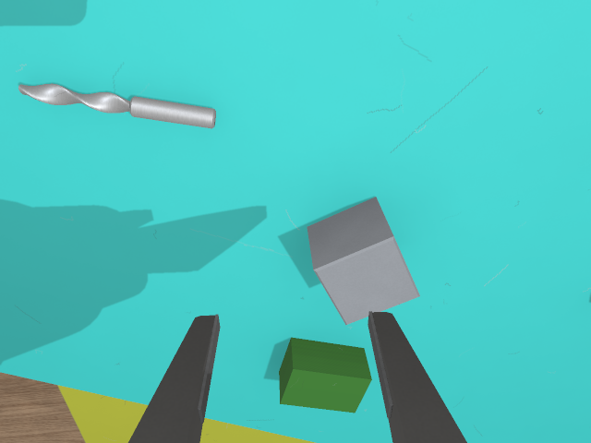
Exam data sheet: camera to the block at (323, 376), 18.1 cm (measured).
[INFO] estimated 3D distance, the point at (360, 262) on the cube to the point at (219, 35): 8 cm
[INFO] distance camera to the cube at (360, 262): 14 cm
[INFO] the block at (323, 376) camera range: 18.1 cm
